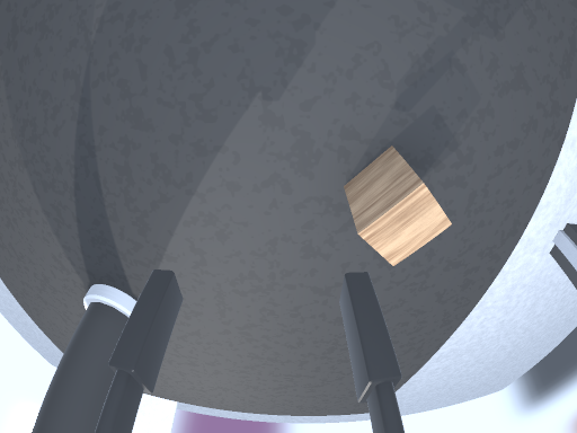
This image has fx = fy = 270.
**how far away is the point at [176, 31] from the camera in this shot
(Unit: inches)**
approximately 4.9 in

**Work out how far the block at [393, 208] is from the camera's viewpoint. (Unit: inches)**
approximately 5.1 in

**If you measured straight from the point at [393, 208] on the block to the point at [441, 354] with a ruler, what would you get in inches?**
approximately 103.4 in

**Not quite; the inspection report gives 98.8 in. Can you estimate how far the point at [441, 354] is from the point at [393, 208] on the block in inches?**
98.8 in

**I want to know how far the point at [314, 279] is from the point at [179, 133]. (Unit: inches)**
approximately 6.1 in

